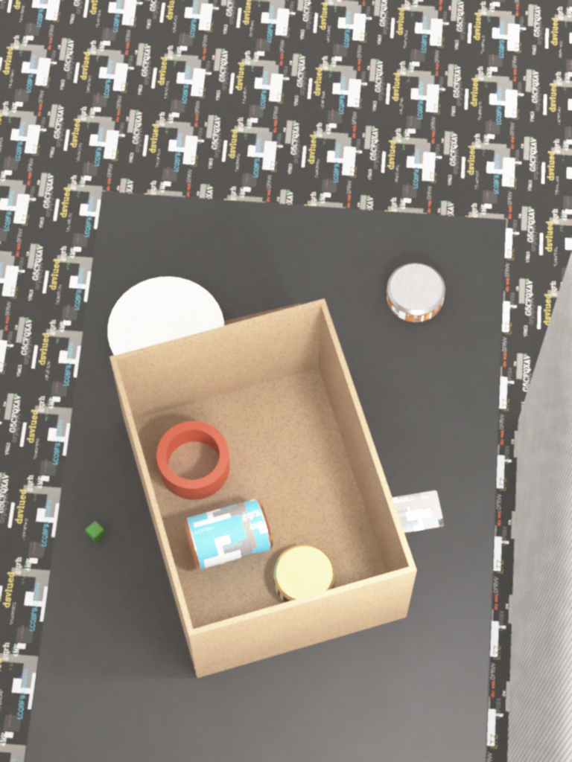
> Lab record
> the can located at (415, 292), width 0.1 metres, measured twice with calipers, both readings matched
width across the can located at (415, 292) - 0.1 metres
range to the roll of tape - 3.04 metres
